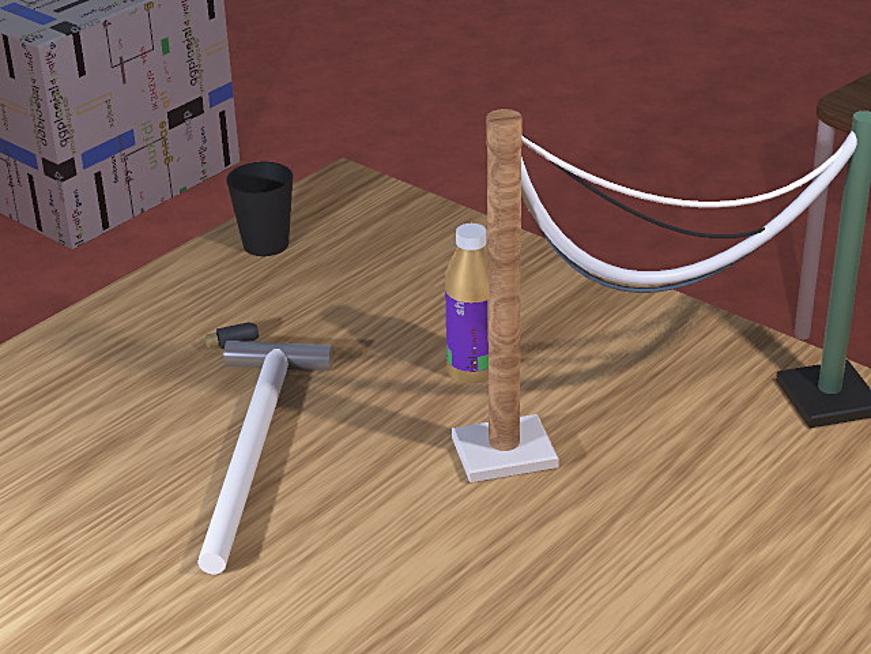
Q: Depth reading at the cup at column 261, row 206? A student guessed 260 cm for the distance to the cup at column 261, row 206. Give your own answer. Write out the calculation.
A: Physical size ≈ 6.3 cm
Endpoints: (234, 209), (290, 209)
Apparent size = 290 - 234 = 56 px
Focal length ≈ 1670 px
Depth = focal length · physical size / apparent size = 1670 · 6.3 / 56 = 187.9 cm
